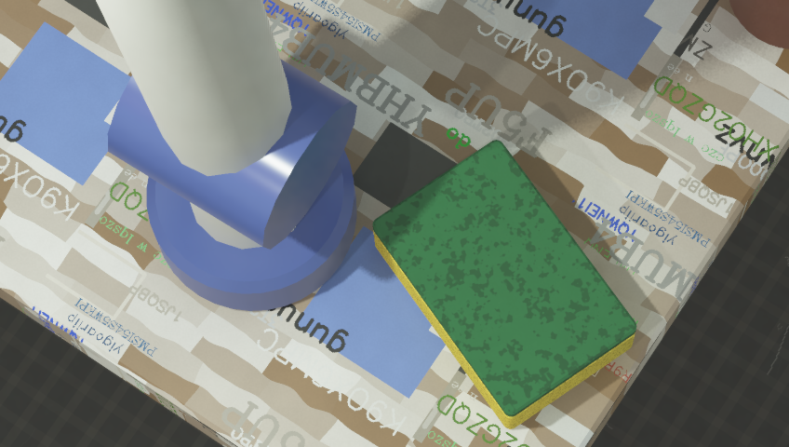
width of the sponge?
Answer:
6.5 centimetres
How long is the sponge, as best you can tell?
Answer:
9.9 centimetres
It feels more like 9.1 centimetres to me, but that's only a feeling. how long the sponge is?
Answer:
9.9 centimetres
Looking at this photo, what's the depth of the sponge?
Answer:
104.5 centimetres
